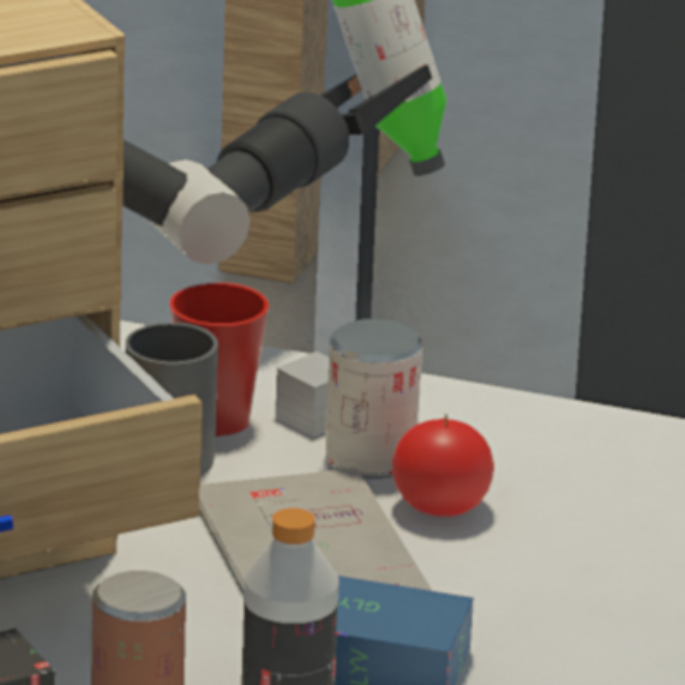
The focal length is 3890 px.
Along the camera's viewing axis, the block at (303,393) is 3.2 m out.
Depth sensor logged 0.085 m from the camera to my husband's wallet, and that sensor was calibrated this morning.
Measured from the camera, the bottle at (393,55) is 3.4 m away.
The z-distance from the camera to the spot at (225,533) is 3 m.
